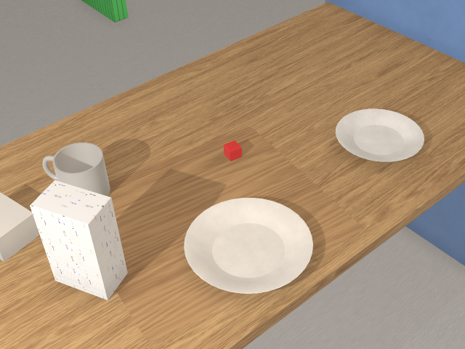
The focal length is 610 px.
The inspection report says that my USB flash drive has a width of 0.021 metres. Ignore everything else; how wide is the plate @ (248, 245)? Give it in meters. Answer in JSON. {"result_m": 0.214}
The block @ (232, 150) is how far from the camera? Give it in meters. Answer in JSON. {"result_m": 1.203}
